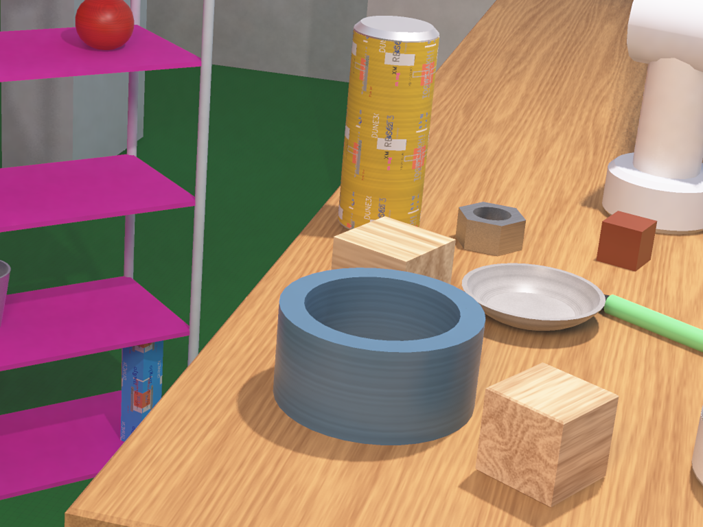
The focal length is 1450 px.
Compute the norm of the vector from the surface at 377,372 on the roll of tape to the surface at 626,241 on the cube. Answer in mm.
~298 millimeters
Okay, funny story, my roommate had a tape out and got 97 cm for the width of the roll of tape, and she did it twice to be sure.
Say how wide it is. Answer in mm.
97 cm can't be right. It looks like about 97 millimeters.
